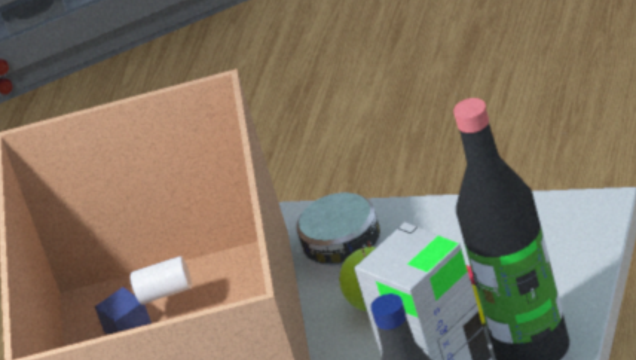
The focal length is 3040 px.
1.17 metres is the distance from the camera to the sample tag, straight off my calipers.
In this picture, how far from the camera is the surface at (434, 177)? Its depth is about 4.62 metres.
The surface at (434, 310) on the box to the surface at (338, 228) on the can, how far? Approximately 0.35 metres.
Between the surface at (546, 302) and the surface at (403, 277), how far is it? Just about 0.18 metres.
